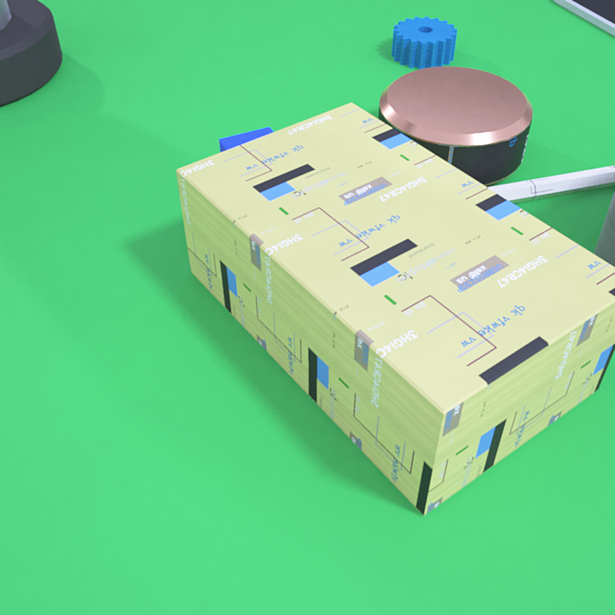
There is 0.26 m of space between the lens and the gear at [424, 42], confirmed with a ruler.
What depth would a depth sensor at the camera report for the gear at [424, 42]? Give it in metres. 0.26 m
